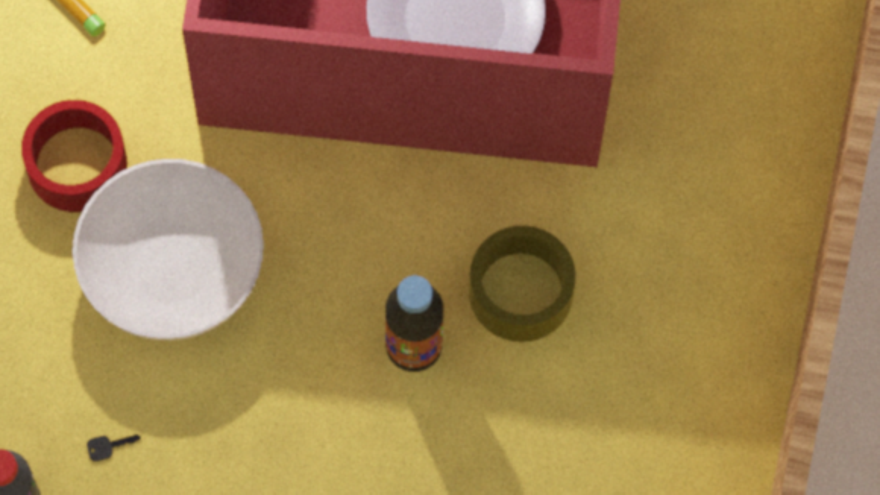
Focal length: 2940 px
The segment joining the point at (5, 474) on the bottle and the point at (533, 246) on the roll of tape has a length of 0.5 m.
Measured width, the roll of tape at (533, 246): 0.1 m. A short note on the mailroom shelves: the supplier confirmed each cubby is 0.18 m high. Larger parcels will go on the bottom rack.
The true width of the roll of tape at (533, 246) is 0.1 m.
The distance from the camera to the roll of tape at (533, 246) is 2.9 m.
